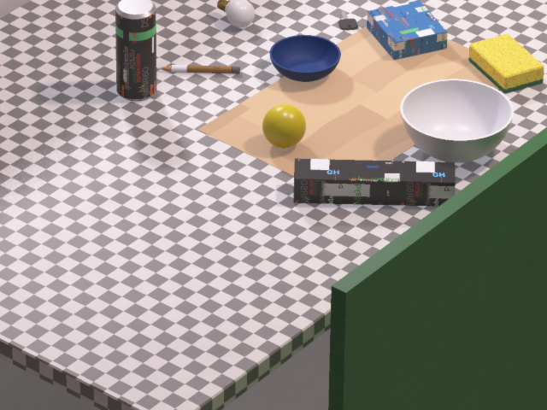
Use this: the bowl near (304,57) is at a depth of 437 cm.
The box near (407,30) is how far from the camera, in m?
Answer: Depth: 4.39 metres.
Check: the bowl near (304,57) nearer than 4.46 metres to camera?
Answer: Yep.
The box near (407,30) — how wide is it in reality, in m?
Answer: 0.08 metres
